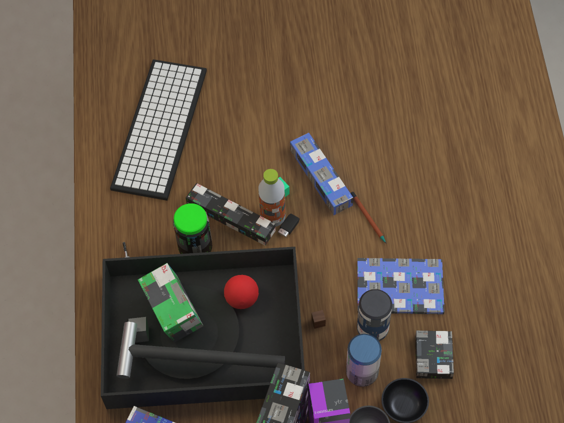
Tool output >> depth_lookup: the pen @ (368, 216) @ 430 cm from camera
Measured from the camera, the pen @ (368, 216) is 430 cm away.
